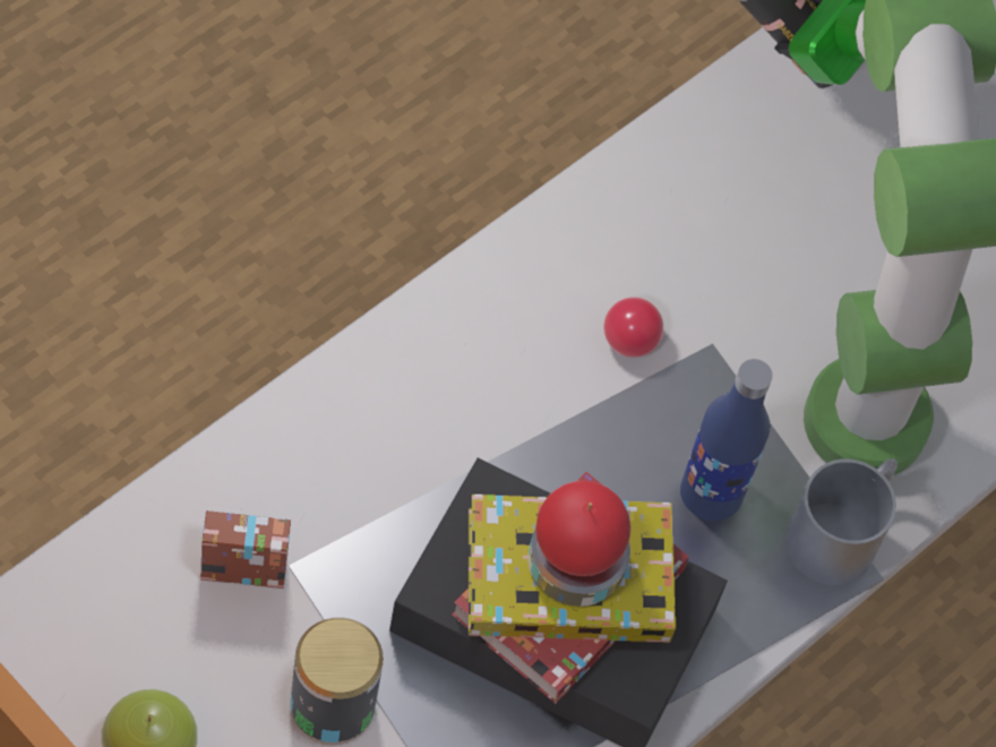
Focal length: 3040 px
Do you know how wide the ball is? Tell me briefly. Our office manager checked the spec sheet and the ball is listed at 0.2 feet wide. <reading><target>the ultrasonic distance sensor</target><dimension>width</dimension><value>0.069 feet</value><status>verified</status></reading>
The ball measures 0.2 feet across.
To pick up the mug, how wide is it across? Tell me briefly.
The mug measures 0.3 feet across.
